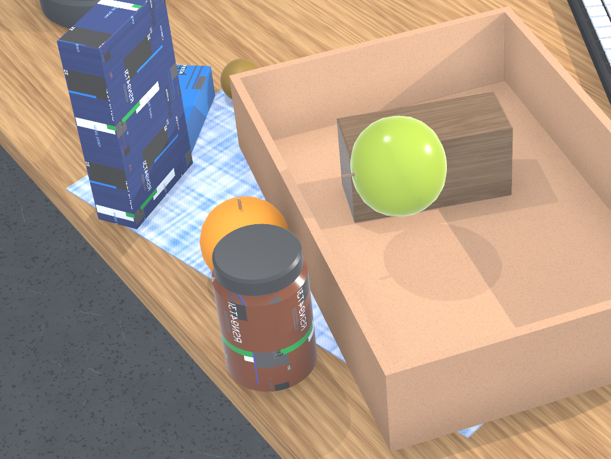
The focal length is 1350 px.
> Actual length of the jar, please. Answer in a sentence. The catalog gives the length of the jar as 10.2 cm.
It's 10.2 cm.
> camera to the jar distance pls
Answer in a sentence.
That's 77.5 cm.
